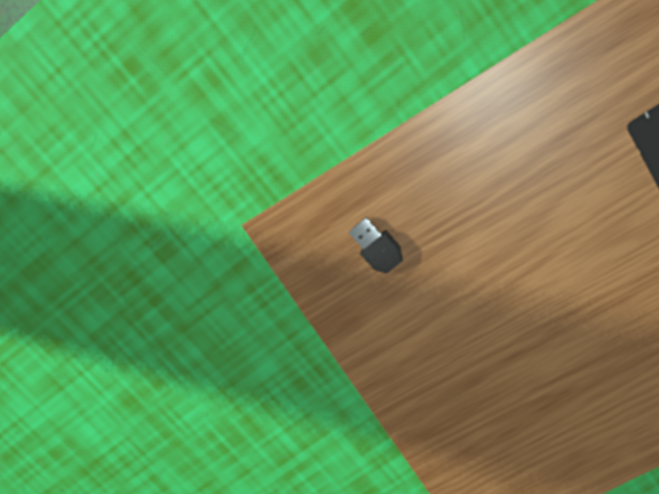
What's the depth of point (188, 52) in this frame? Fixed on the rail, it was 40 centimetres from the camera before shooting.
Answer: 40 centimetres
